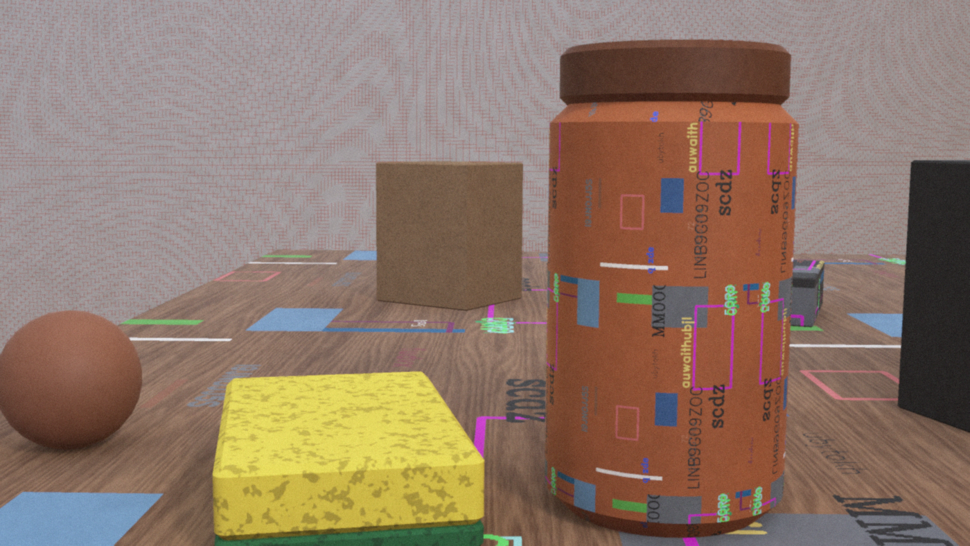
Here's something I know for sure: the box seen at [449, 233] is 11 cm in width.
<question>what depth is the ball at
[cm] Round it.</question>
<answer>40 cm</answer>
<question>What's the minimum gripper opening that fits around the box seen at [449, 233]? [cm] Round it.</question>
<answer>11 cm</answer>
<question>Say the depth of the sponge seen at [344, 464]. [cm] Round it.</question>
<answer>31 cm</answer>
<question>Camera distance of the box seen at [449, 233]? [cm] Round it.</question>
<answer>77 cm</answer>
